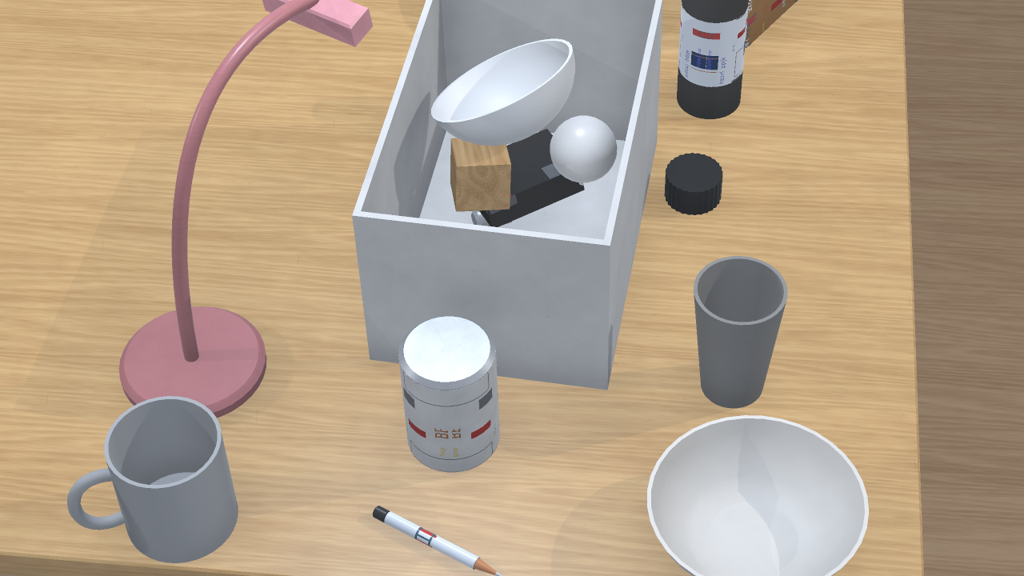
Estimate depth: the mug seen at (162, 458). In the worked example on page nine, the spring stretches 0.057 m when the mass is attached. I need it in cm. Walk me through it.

True span ≈ 11.6 cm
Endpoints: (104, 447), (238, 510)
Span in the image = √((238 - 104)² + (510 - 447)²) = 148 px
Focal length ≈ 1910 px
Distance = focal length · true span / span in the image = 1910 · 11.6 / 148 = 149.7 cm
